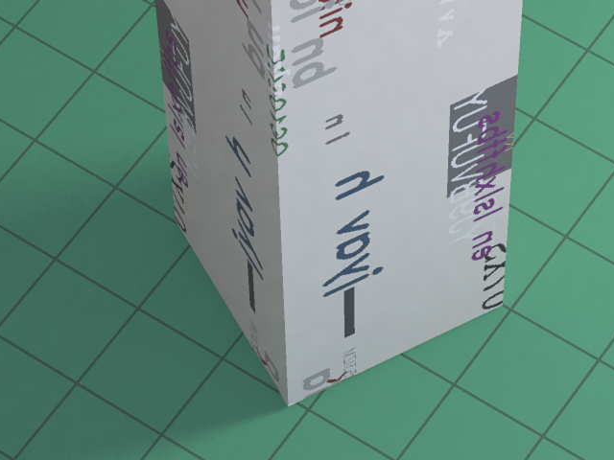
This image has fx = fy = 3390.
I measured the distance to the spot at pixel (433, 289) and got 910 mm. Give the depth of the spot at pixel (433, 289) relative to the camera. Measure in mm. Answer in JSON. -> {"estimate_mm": 910}
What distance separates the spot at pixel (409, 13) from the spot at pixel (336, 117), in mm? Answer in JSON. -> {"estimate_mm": 36}
